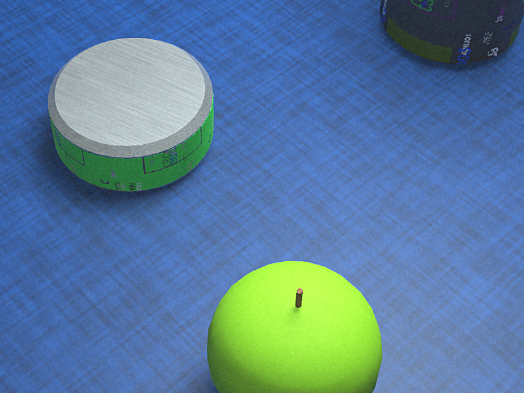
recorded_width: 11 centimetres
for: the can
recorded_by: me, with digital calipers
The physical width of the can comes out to 11 centimetres.
